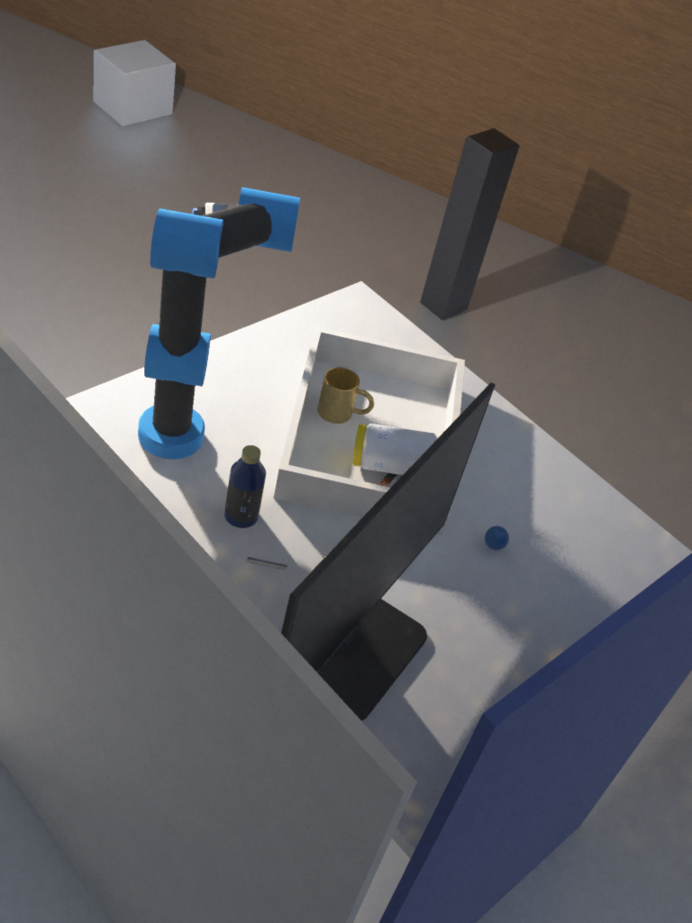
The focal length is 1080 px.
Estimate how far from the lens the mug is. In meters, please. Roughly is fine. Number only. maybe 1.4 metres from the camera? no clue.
2
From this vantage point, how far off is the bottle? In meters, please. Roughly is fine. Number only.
1.7
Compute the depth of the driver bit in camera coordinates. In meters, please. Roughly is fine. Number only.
1.8
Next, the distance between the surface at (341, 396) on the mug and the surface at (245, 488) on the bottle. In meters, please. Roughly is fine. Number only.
0.3
